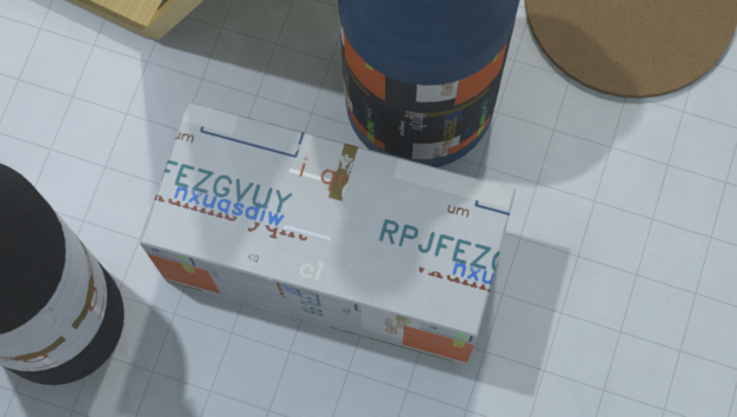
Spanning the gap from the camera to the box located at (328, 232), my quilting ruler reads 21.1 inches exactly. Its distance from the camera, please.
21.1 inches
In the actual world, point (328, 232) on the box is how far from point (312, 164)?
about 1.1 inches
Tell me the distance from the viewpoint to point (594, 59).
about 24.6 inches
